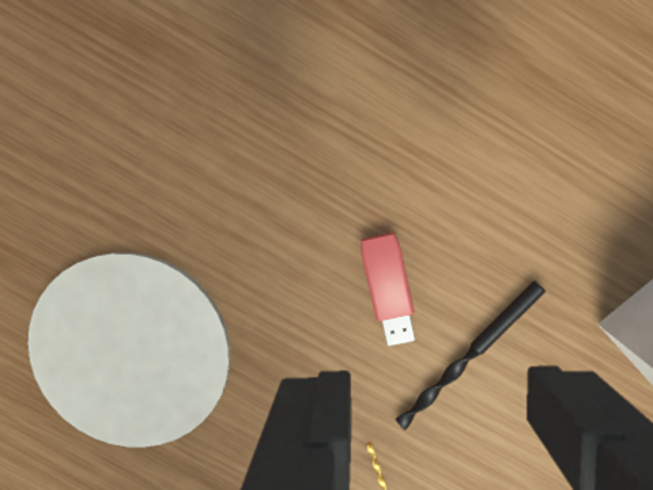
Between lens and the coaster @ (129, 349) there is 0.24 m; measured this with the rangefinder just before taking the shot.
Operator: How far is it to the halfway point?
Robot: 0.12 m
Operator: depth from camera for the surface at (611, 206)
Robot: 0.21 m
